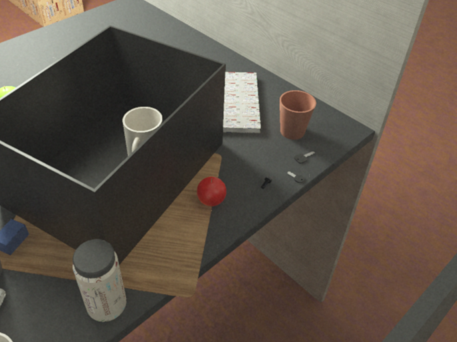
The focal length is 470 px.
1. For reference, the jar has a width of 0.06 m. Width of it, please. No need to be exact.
0.06 m.
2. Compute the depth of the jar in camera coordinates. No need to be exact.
Approx. 0.67 m.
